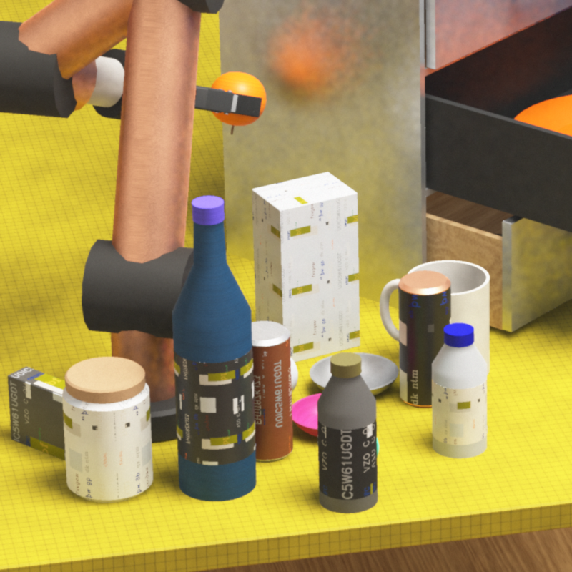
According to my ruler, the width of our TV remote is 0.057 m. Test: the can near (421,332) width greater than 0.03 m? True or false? true
